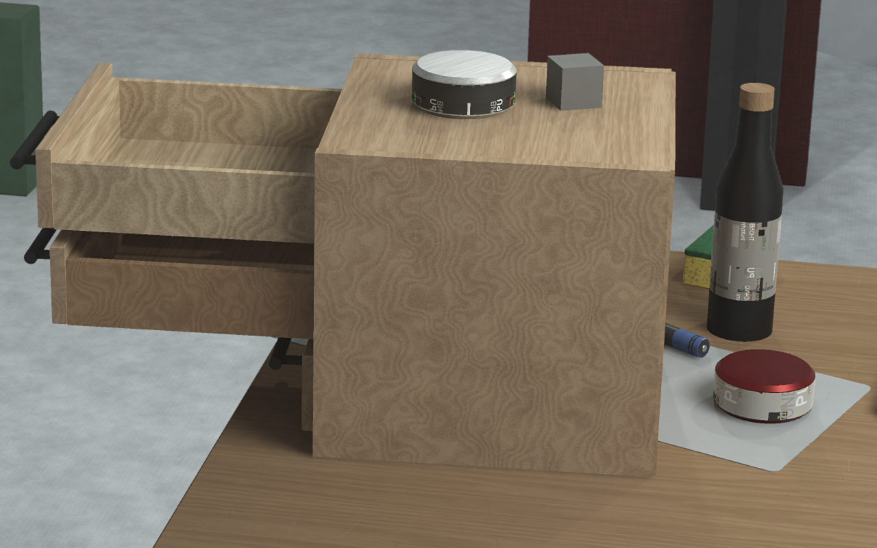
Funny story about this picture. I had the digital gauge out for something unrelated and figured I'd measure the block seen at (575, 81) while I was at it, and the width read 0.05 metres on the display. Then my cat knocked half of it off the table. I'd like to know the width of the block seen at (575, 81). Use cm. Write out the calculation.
Real span: about 5.0 cm (as stated)
So the width is 5.0 cm.
